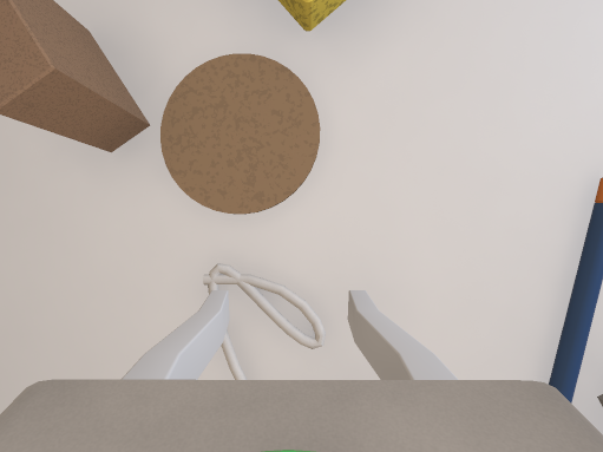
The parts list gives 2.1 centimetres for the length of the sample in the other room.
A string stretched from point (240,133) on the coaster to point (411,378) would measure 14 centimetres.
